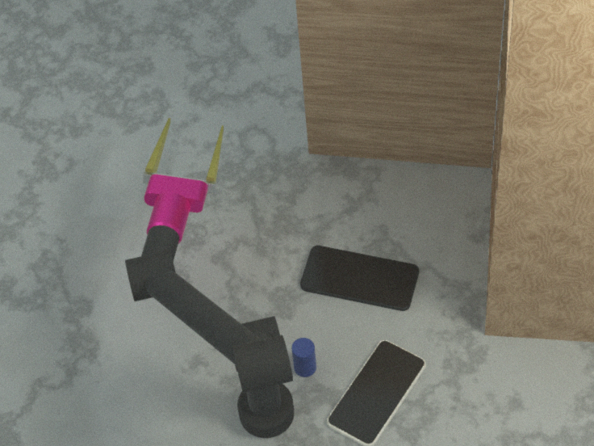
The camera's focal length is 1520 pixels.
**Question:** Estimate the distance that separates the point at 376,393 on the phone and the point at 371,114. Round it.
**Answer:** Approximately 41 centimeters

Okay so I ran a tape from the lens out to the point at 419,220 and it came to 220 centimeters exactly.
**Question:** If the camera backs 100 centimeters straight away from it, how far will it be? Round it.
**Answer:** 320 centimeters

